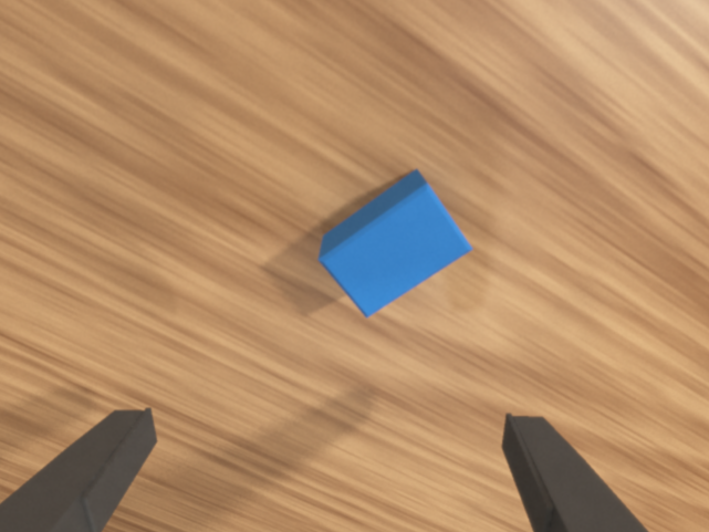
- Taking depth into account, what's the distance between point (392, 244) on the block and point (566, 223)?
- 0.058m
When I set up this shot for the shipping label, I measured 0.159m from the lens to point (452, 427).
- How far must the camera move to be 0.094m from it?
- 0.065m
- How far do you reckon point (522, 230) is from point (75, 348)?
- 0.148m
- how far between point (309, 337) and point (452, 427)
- 0.063m
